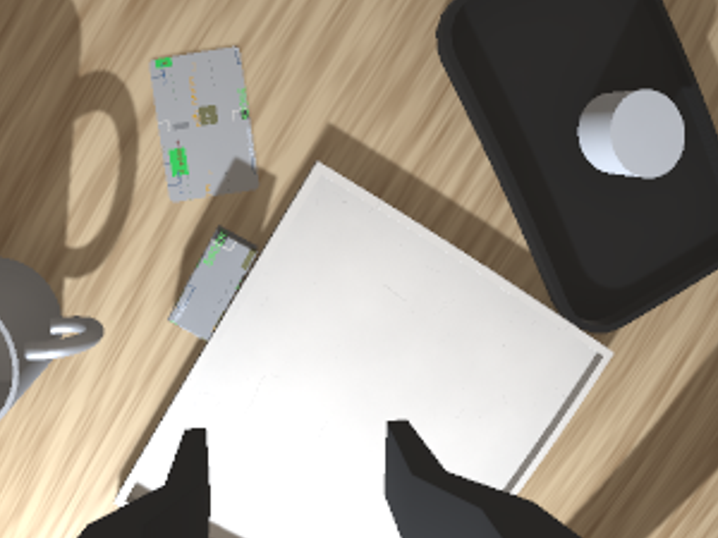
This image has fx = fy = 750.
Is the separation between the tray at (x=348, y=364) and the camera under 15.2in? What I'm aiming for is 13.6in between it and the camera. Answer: Nope.
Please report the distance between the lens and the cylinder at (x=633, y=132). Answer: It's roughly 16.2in from the lens.
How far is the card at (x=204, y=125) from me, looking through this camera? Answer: 16.8in.
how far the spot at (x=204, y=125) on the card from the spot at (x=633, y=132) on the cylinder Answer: Roughly 9.9in.
